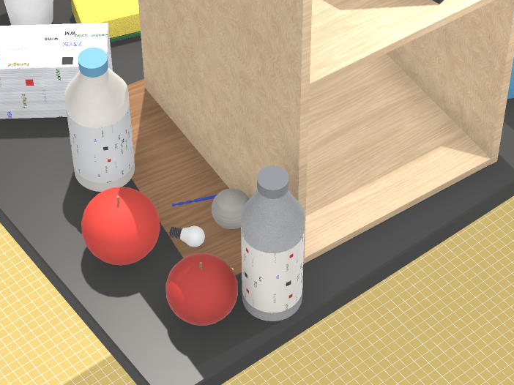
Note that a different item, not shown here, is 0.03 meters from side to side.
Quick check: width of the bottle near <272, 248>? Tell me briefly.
Just about 0.06 meters.
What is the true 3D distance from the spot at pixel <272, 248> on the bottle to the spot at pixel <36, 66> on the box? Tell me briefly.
About 0.38 meters.
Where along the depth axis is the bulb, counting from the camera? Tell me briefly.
Close to 1.73 meters.
